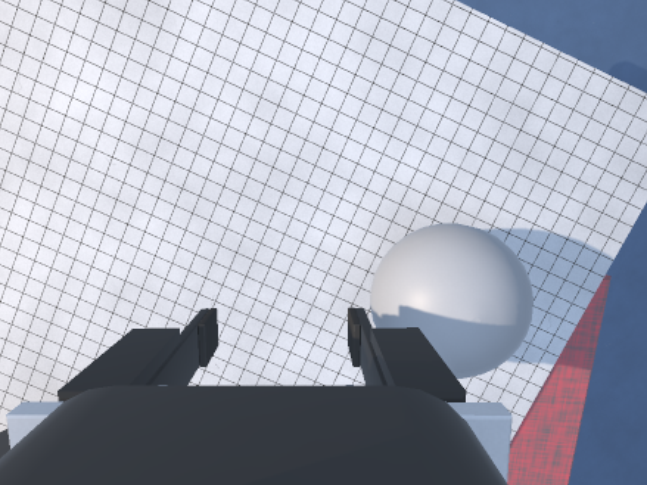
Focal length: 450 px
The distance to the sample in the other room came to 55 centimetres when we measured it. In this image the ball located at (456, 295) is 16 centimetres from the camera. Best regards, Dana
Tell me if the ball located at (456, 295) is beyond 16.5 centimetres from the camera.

No.

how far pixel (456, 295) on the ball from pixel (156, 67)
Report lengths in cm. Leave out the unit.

16.4

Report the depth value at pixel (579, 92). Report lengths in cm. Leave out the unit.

21.5

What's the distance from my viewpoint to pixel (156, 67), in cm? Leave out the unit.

20.6

